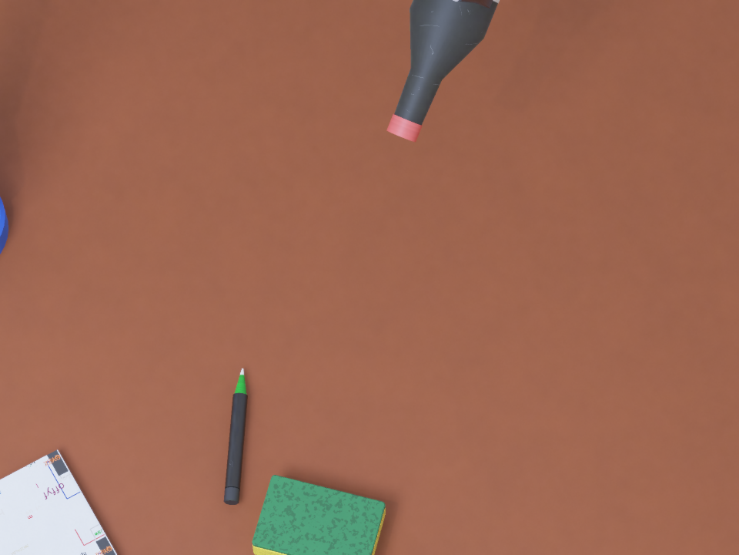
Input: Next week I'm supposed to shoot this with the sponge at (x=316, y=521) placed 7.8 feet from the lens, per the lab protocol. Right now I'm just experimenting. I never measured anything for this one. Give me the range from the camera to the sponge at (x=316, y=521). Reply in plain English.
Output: The sponge at (x=316, y=521) is at a depth of 8 feet.
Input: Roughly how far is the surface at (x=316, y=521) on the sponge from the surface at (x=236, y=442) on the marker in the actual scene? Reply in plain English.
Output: The Euclidean distance from the surface at (x=316, y=521) on the sponge to the surface at (x=236, y=442) on the marker measures 0.4 feet.
